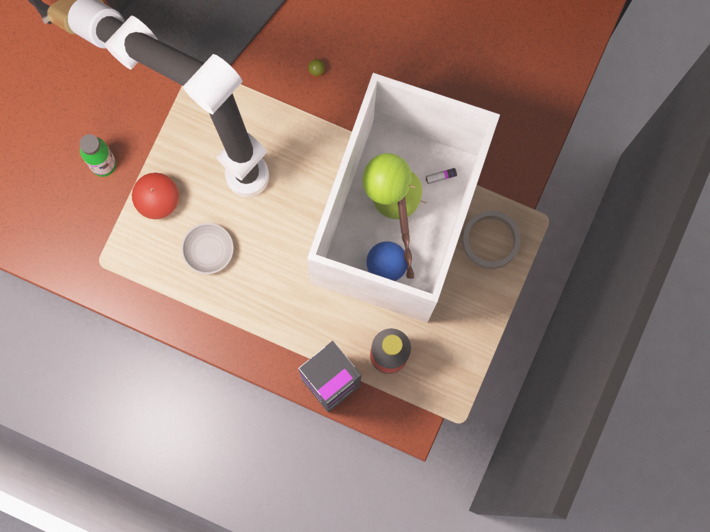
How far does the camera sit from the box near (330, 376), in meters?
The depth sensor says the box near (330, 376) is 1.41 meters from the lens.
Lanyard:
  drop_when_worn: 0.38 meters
1.41 meters
